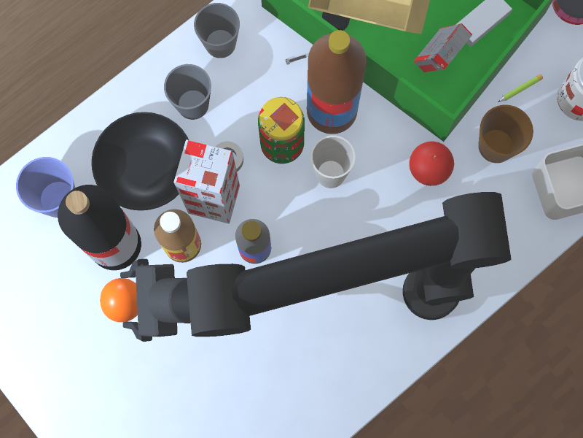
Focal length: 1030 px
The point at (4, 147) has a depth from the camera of 242.6 centimetres.
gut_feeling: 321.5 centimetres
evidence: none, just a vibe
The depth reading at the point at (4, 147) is 242.6 centimetres.
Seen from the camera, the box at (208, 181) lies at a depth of 152.8 centimetres.
